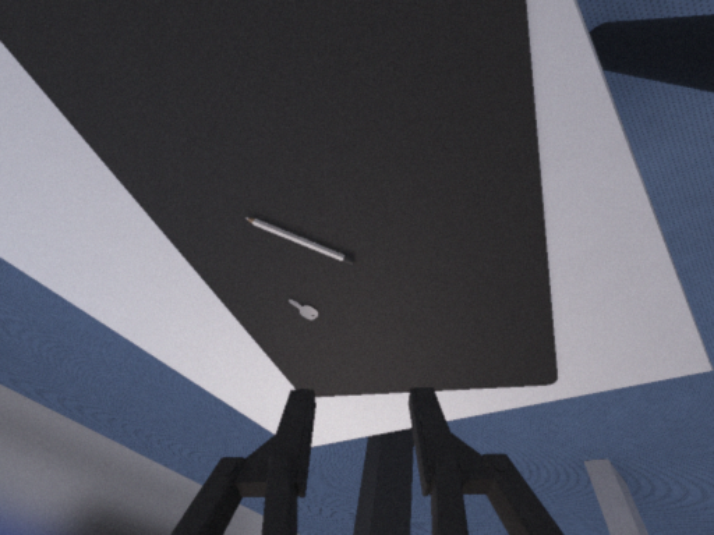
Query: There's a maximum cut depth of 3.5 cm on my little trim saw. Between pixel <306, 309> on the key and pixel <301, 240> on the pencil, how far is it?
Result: Approximately 11.7 cm.
